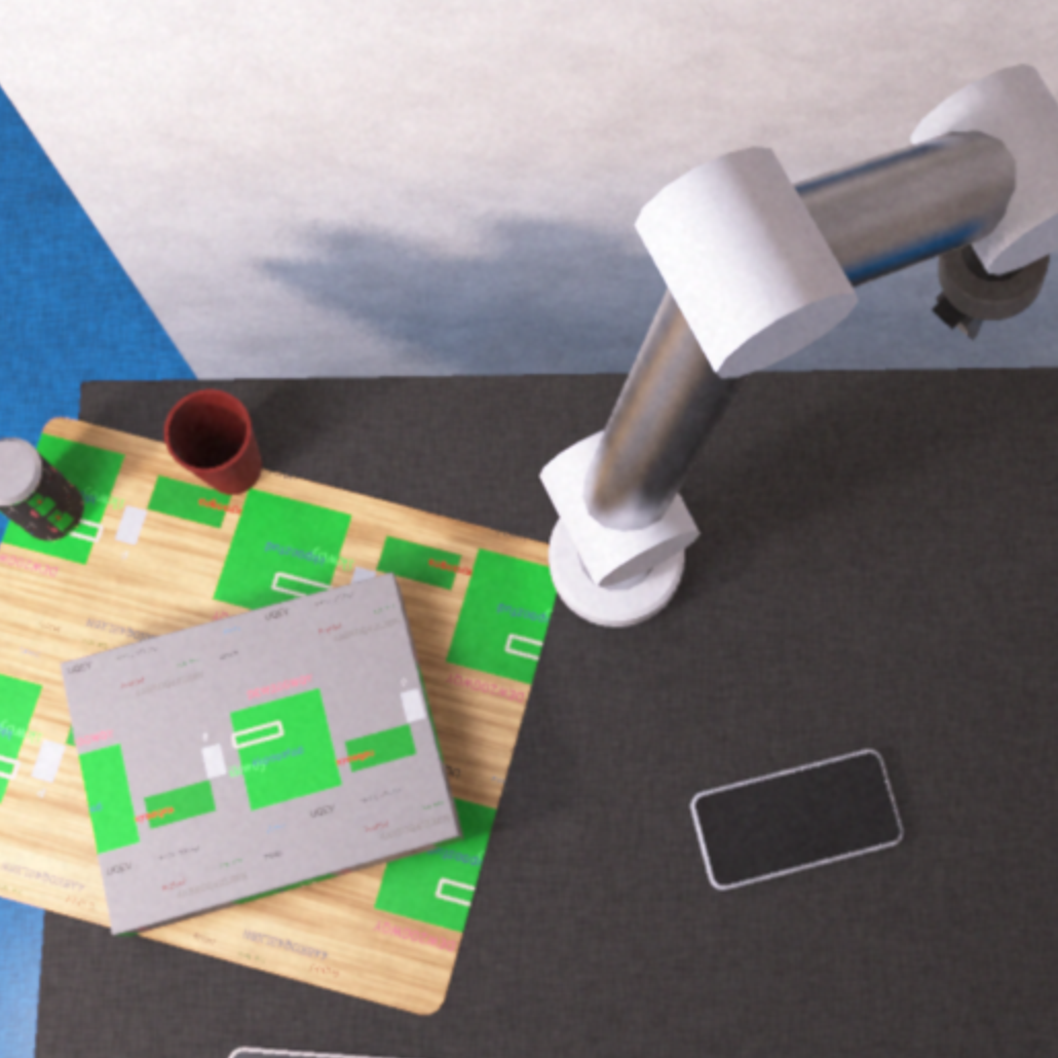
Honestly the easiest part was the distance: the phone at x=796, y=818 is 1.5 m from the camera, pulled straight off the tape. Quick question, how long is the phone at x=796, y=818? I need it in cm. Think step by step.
Distance from the camera ~ 150.0 cm (as stated)
Opposite edges: (700, 844), (889, 794)
Span in pixels = sqrt((889 - 700)**2 + (844 - 794)**2) = 196 px
Focal length ~ 1900 px
Actual span = distance from the camera * span in pixels / focal length = 150.0 * 196 / 1900 = 15.5 cm
